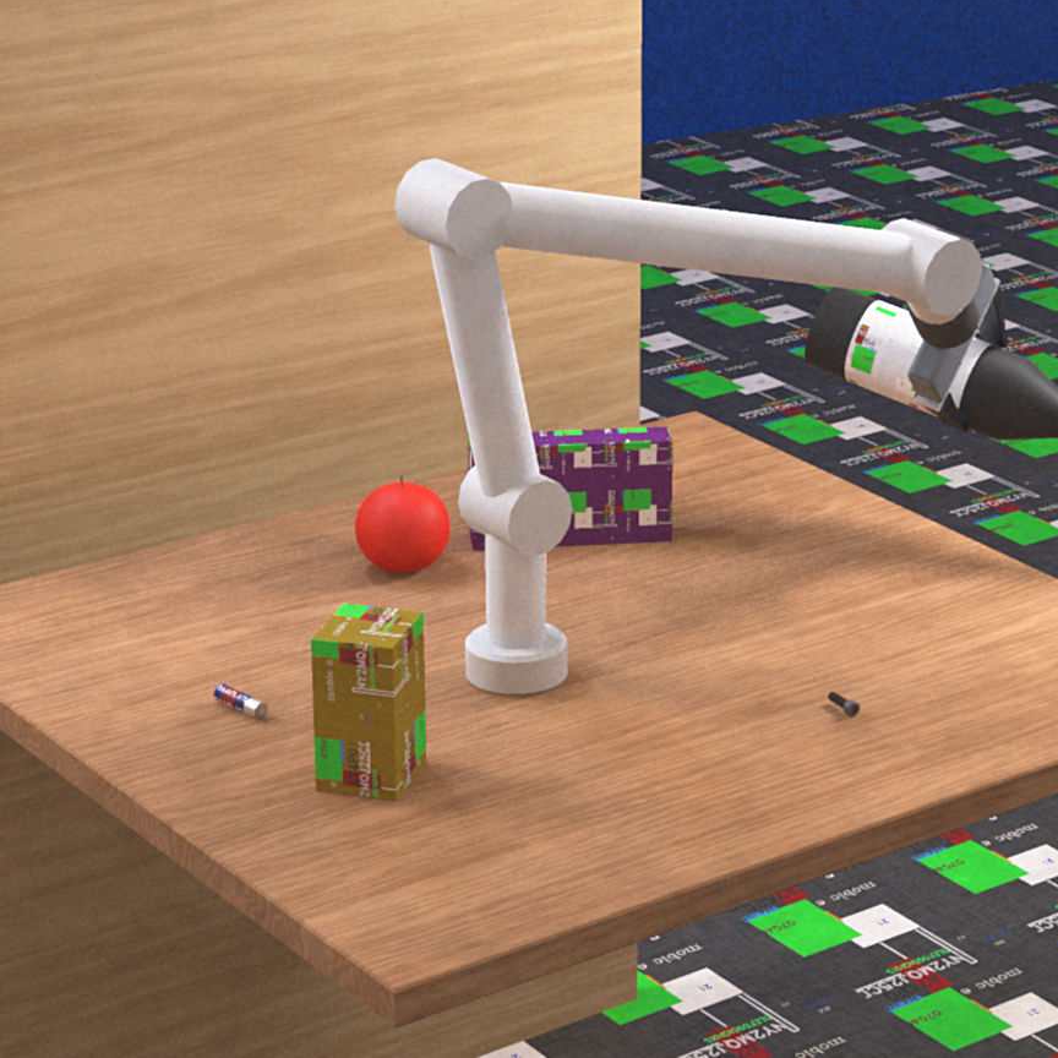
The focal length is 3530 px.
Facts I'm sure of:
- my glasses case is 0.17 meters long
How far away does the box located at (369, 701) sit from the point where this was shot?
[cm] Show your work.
Physical size ~ 14.2 cm
Opposite edges: (367, 606), (370, 797)
Size in pixels = sqrt((370 - 367)**2 + (797 - 606)**2) = 191 px
Depth = focal length * physical size / size in pixels = 3530 * 14.2 / 191 = 262.4 cm
